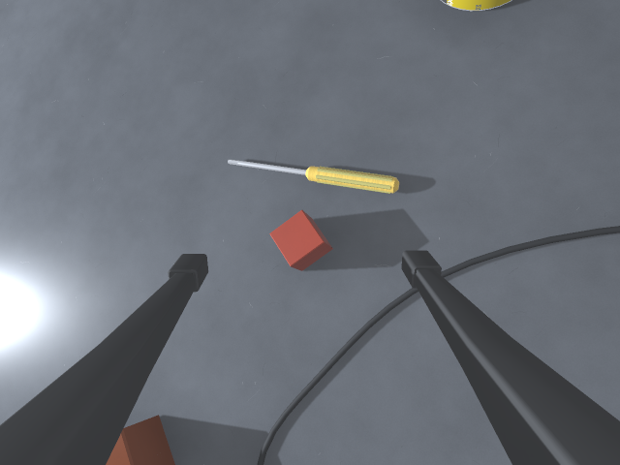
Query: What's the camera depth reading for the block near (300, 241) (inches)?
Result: The block near (300, 241) sits about 11 inches away.
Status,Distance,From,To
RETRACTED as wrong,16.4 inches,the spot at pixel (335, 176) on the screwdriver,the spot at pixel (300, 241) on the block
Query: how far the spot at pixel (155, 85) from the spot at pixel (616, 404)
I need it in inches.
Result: Around 17.5 inches.
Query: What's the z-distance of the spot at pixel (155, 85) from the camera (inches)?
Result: I'd estimate 15.1 inches.
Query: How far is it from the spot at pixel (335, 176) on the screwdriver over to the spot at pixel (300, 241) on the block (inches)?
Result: approx 2.4 inches
